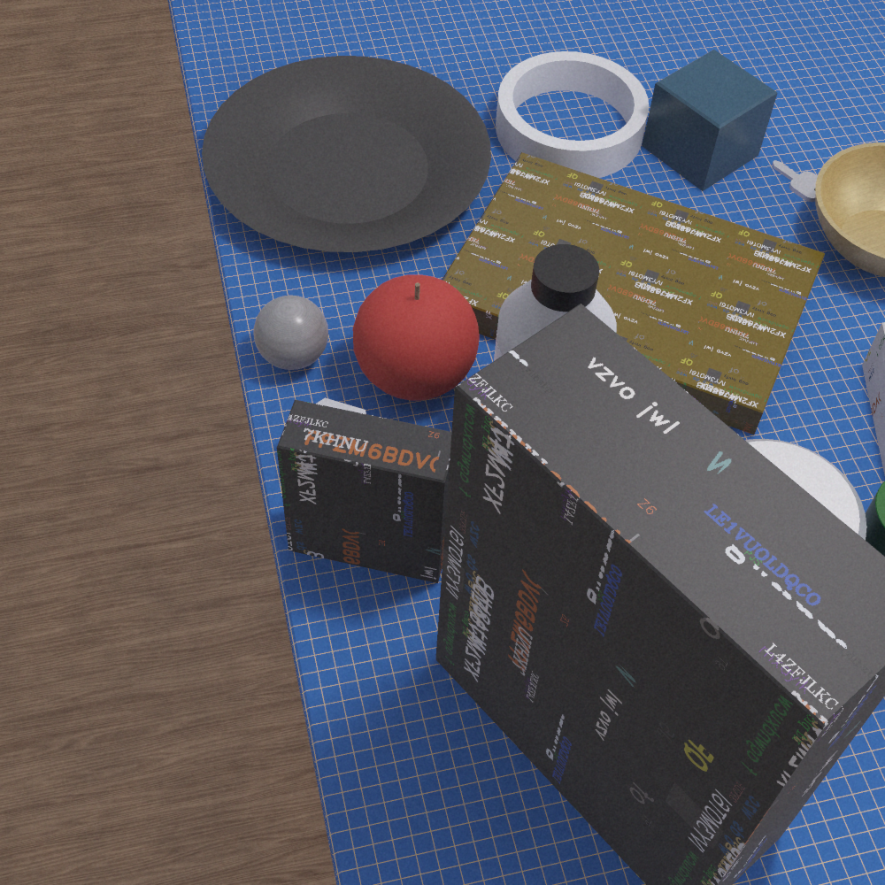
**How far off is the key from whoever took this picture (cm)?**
Around 80.2 centimeters.

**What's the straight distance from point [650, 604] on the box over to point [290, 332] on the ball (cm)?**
Around 31.9 centimeters.

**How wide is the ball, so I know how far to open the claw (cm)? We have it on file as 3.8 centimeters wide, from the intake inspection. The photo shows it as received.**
3.8 centimeters.

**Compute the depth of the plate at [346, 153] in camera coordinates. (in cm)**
Around 79.2 centimeters.

